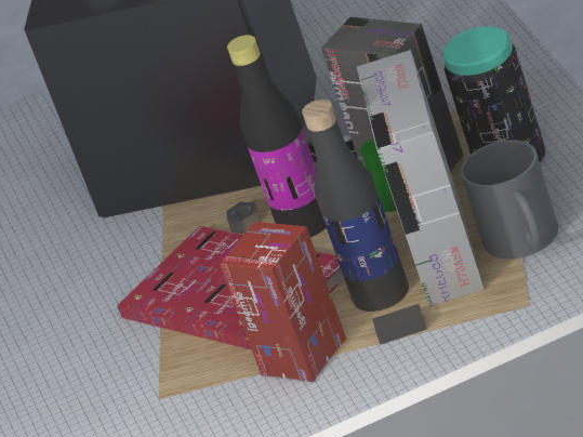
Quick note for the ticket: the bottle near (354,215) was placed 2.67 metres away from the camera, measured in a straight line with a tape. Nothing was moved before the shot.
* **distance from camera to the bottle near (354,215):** 2.67 metres
